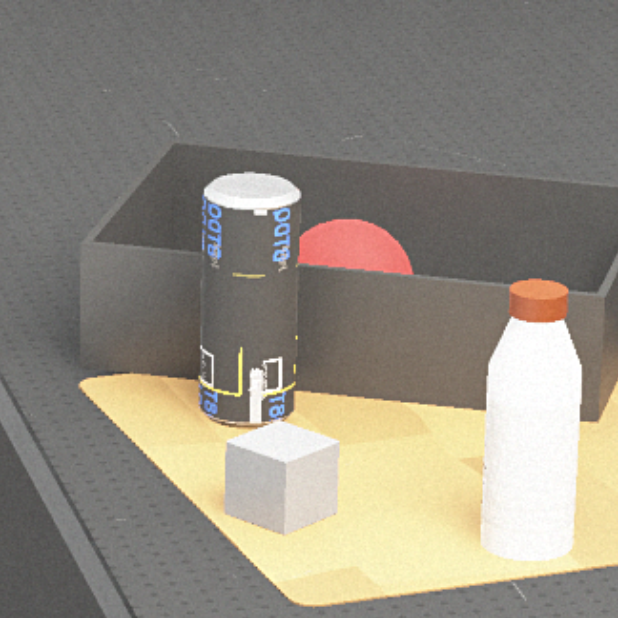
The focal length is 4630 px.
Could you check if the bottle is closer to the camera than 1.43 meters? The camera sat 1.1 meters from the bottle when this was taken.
Yes.
